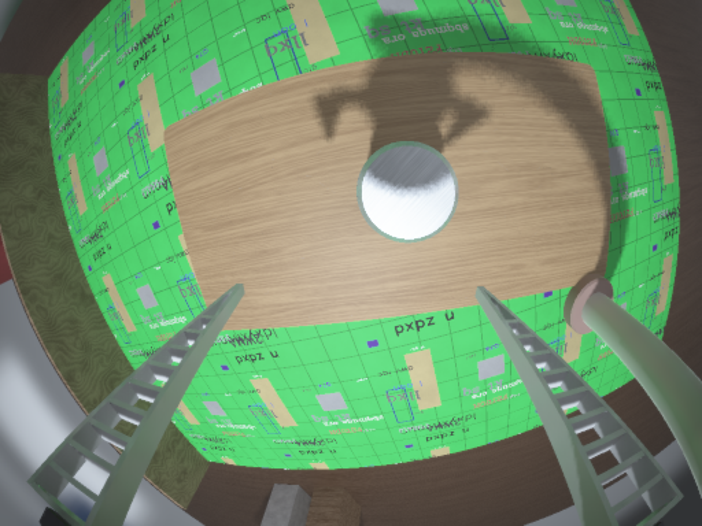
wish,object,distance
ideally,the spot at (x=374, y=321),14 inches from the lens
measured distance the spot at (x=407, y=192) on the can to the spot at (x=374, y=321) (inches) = 8
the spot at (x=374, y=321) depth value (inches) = 13.7
